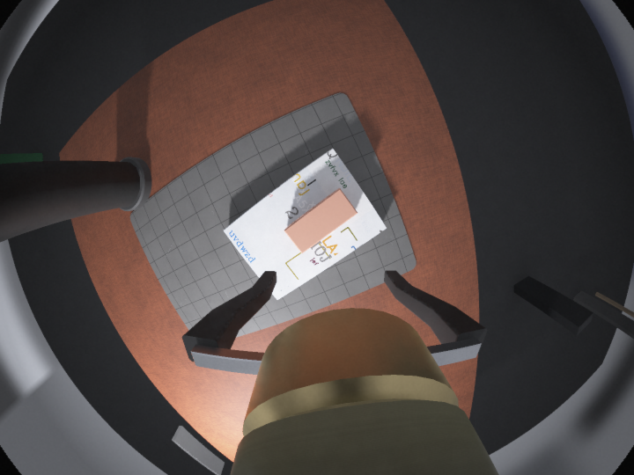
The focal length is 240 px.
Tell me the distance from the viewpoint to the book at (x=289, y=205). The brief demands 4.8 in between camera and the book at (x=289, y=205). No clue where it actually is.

Approx. 11.5 in

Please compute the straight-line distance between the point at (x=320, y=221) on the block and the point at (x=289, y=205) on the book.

Approx. 1.9 in

